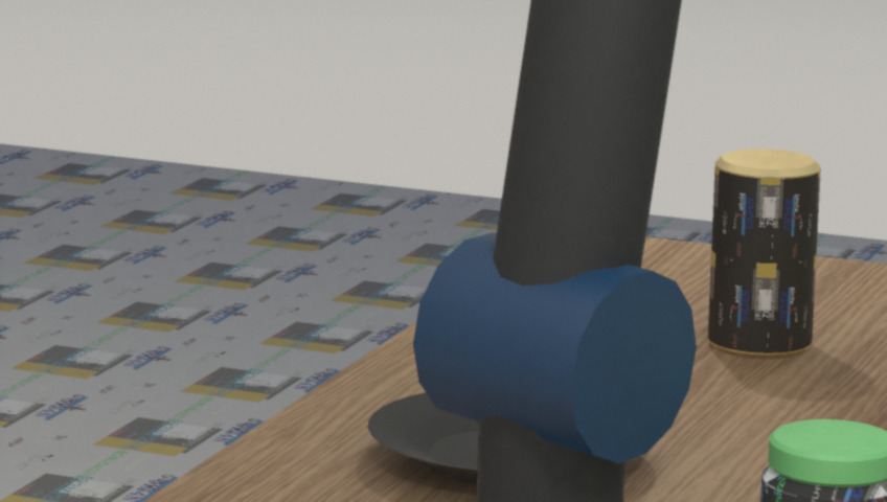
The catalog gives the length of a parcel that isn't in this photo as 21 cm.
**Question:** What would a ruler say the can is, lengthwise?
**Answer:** 13 cm

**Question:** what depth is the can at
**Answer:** 204 cm

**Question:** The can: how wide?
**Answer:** 7 cm

